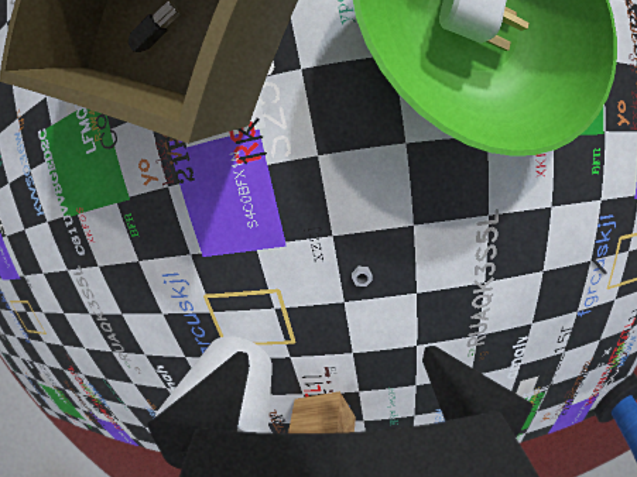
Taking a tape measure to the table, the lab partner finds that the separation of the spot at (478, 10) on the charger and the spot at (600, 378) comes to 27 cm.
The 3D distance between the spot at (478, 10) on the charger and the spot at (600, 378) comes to 27 cm.
